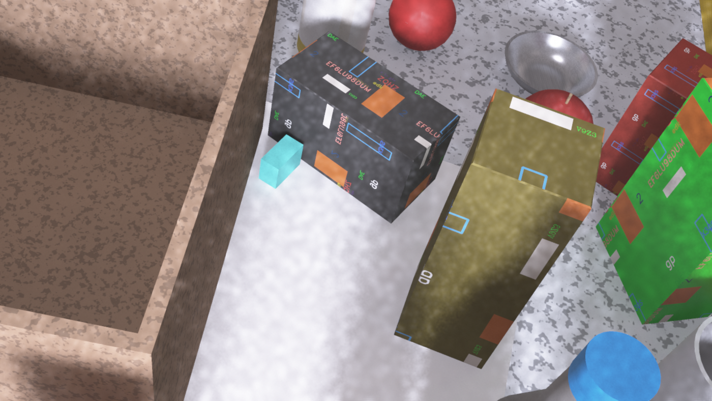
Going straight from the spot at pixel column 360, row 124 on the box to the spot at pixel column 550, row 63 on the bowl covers 29 cm.
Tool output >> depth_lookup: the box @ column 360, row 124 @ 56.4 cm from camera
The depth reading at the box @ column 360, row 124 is 56.4 cm.
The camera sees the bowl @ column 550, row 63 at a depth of 76.8 cm.
